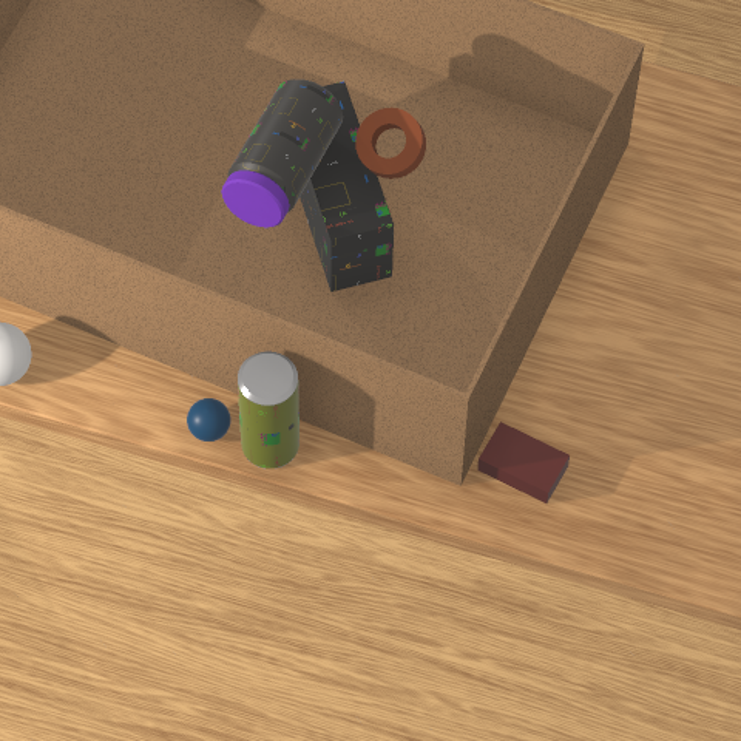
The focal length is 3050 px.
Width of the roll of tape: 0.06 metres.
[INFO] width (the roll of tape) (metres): 0.06
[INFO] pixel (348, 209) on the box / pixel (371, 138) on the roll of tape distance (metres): 0.06
